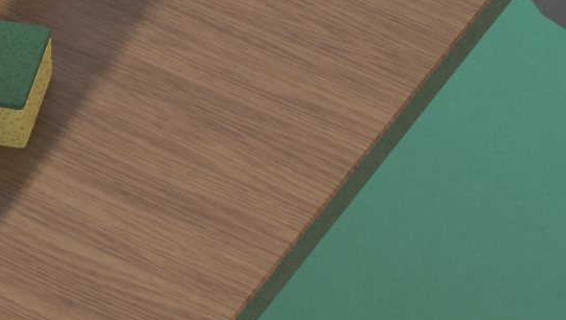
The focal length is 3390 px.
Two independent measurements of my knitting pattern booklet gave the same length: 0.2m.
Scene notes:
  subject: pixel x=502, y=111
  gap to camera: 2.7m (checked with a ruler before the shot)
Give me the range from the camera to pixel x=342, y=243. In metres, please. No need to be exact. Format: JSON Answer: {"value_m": 2.6}
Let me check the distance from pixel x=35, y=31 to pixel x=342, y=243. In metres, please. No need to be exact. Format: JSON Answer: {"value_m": 0.7}
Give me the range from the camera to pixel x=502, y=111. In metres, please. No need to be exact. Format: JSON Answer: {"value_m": 2.7}
